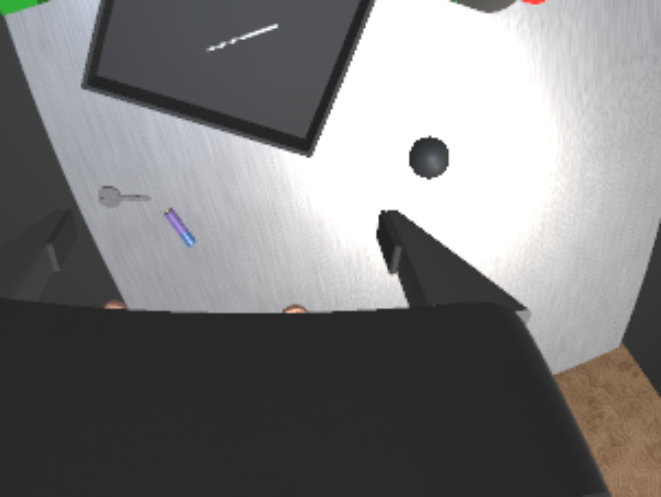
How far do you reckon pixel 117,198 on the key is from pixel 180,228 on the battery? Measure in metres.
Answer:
~0.07 m
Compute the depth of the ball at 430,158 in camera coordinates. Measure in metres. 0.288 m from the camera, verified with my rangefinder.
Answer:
The camera is 0.288 m from the ball at 430,158.
